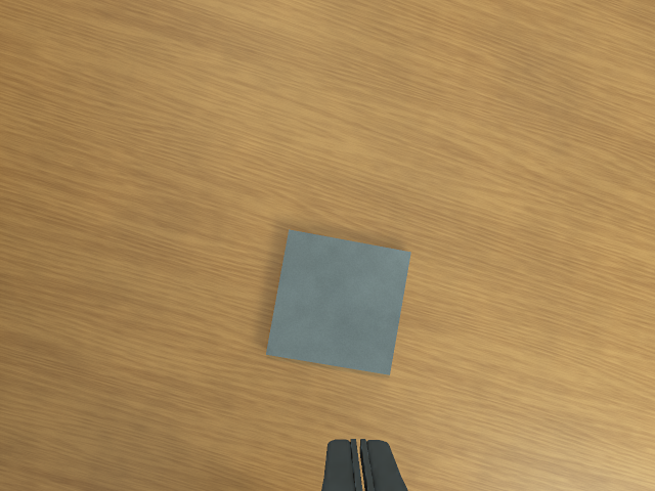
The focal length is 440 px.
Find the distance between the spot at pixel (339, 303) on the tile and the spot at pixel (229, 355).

roughly 76 millimeters

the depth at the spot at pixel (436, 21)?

It's roughly 286 millimeters from the lens.

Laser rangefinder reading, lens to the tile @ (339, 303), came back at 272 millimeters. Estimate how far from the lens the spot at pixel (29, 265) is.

265 millimeters from the camera.

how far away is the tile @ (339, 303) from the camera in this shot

Based on your figure, 272 millimeters.

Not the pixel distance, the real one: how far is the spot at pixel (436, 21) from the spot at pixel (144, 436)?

322 millimeters

